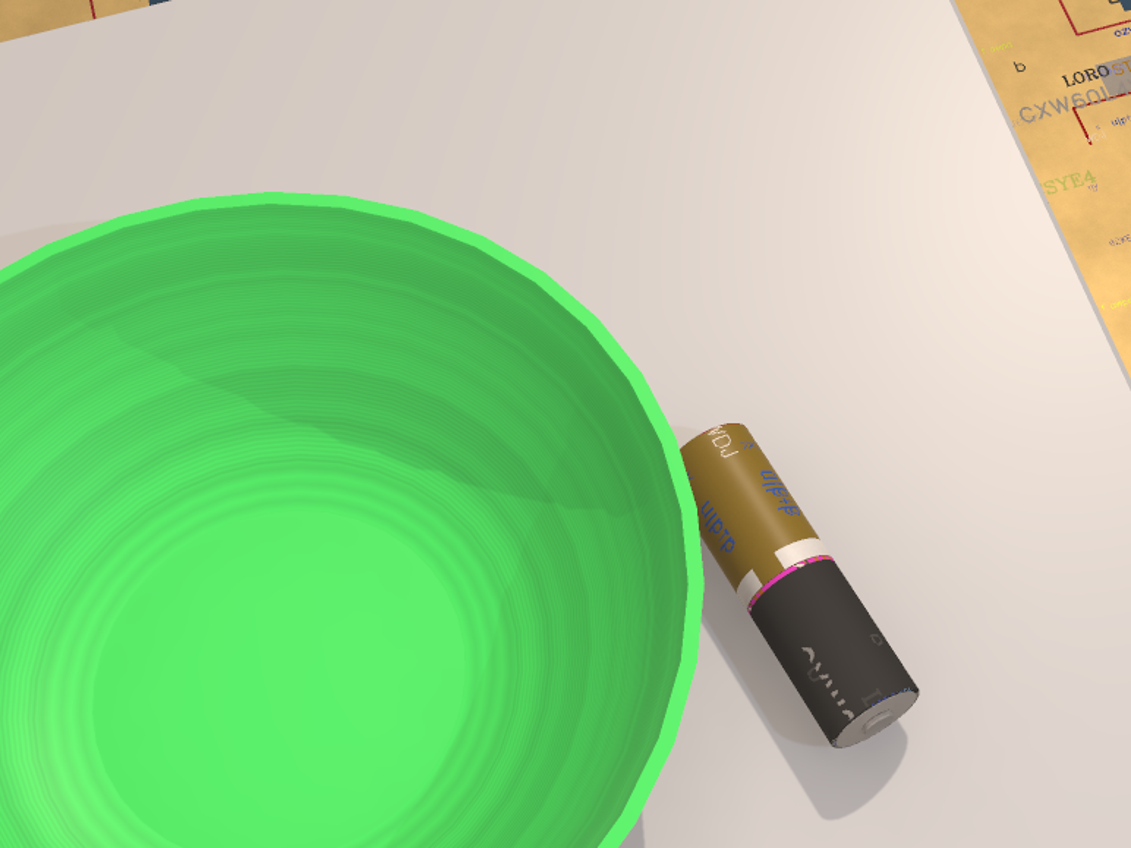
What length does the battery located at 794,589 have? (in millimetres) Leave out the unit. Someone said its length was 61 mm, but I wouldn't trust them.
73
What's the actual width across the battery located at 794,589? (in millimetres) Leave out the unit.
20
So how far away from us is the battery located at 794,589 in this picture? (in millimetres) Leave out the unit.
391
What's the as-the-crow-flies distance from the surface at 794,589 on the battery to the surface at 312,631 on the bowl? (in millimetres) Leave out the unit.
103
